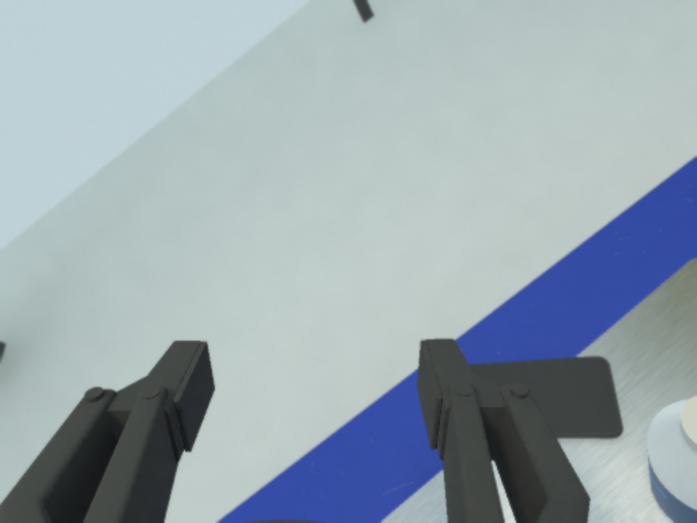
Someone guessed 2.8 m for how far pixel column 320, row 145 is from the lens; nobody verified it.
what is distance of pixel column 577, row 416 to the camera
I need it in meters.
0.365
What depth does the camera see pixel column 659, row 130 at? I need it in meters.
1.345
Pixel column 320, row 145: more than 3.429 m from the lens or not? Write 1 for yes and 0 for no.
0
